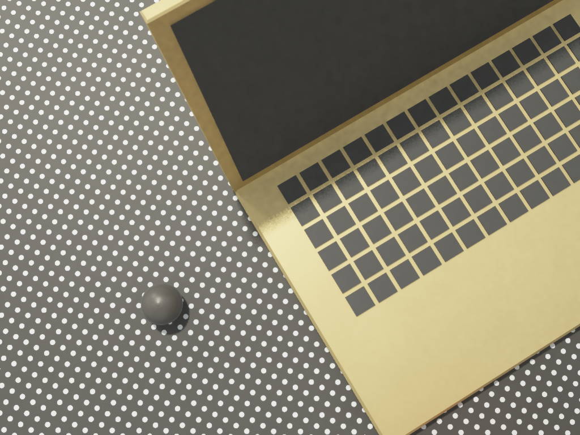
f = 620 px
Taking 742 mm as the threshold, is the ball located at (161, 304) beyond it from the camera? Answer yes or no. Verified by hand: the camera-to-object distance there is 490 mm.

no

